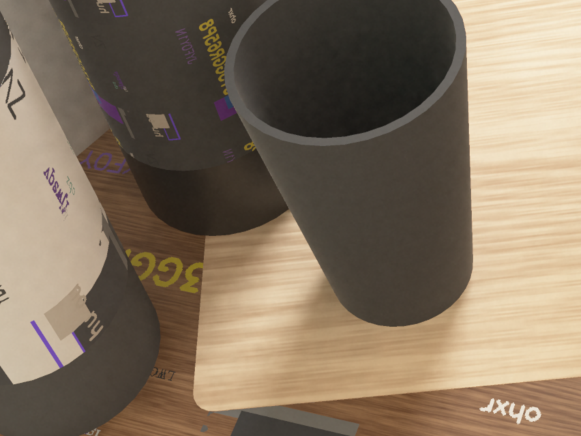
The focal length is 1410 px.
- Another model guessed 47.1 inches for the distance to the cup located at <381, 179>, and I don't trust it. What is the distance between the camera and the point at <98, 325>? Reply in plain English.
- 18.7 inches, roughly.
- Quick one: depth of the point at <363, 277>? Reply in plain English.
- Around 18.7 inches.
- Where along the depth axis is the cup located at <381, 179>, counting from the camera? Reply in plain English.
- Roughly 16.7 inches from the viewpoint.
